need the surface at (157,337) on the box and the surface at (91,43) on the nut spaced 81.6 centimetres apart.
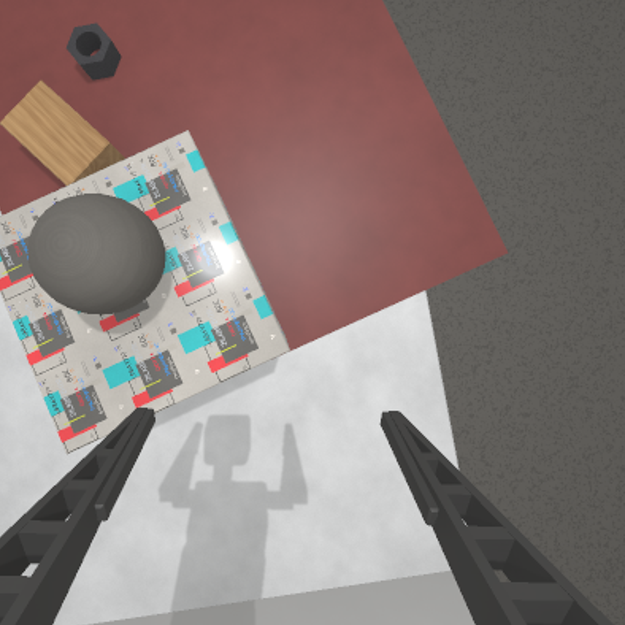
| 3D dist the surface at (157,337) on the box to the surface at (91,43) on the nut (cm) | 31.5 |
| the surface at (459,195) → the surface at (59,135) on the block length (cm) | 38 |
